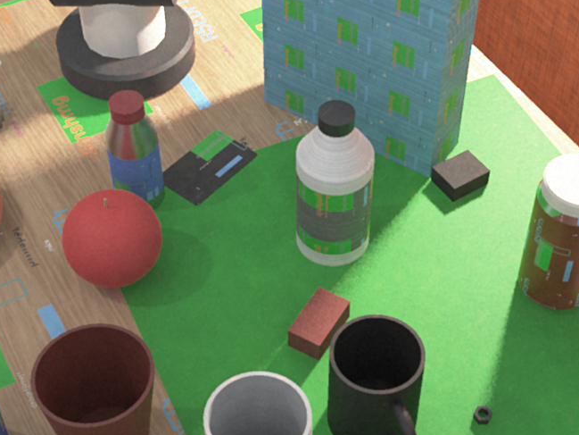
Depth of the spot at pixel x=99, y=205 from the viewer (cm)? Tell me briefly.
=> That's 96.5 cm.
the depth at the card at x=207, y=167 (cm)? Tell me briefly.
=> Close to 110 cm.
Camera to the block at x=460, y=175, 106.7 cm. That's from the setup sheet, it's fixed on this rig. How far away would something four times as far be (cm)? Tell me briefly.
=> It works out to 426.8 cm.
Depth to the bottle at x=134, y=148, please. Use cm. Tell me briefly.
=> The camera is 100.1 cm from the bottle at x=134, y=148.
